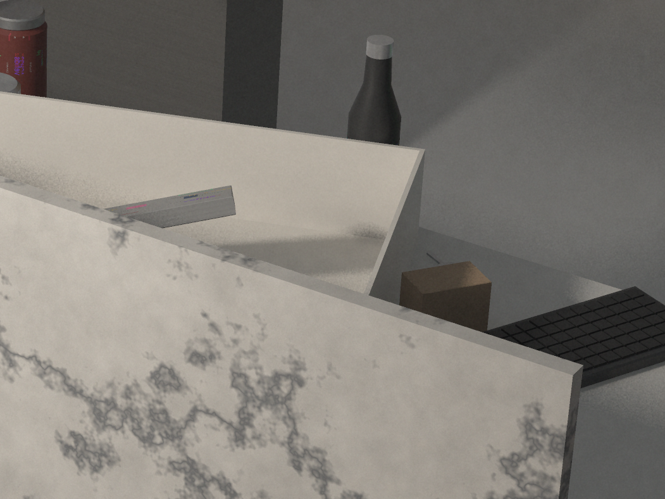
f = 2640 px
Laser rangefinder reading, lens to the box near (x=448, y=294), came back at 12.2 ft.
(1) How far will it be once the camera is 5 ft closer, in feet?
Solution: 7.2 ft.
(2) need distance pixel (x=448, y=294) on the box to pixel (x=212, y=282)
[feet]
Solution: ~2.3 ft.
